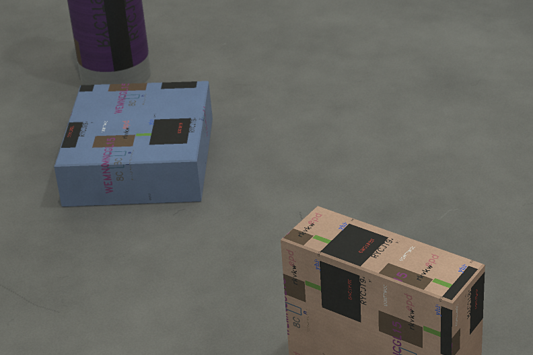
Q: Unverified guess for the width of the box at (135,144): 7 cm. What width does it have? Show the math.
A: Depth ≈ 67.3 cm
Edges: (60, 146), (208, 141)
Size in the image = √((208 − 60)² + (146 − 141)²) = 148 px
Focal length ≈ 1240 px
True size = depth × size in the image ÷ focal length = 67.3 × 148 ÷ 1240 = 8.0 cm
